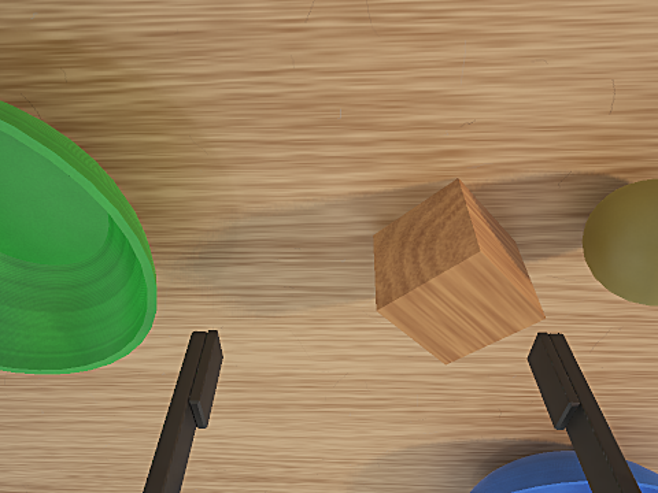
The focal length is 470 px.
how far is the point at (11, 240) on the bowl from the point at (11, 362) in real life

Around 0.046 m.

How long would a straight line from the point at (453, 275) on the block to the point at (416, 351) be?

Around 0.094 m.

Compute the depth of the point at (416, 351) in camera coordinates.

Around 0.22 m.

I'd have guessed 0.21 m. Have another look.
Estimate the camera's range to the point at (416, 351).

Around 0.22 m.

